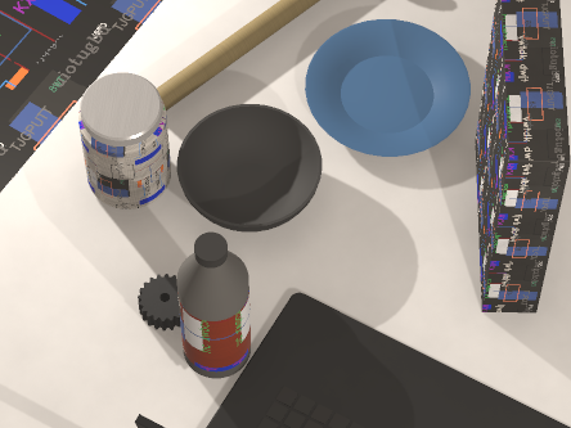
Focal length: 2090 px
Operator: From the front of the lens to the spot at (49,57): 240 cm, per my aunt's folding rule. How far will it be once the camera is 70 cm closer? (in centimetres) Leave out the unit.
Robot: 170
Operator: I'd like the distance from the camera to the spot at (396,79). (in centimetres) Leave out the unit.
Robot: 165
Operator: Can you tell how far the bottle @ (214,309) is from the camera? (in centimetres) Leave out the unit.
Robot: 143
